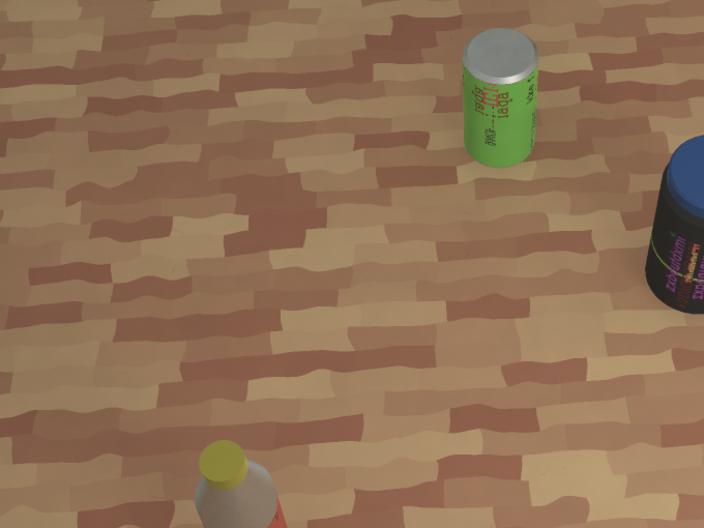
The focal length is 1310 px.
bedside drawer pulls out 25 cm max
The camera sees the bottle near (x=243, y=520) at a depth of 89 cm.
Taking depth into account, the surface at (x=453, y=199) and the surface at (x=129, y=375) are 33 cm apart.
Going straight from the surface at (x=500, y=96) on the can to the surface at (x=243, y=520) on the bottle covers 44 cm.
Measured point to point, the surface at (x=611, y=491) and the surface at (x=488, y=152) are 34 cm apart.
